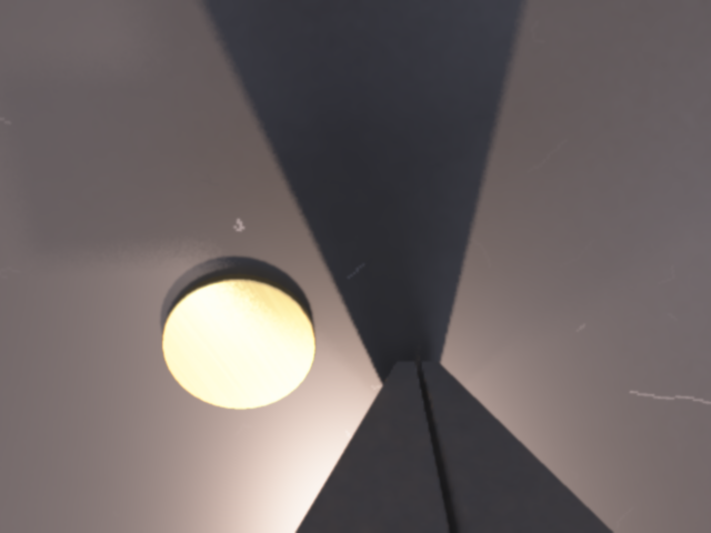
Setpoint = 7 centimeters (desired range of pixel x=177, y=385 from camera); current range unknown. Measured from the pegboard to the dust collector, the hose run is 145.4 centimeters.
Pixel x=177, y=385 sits 9.7 centimeters from the camera.
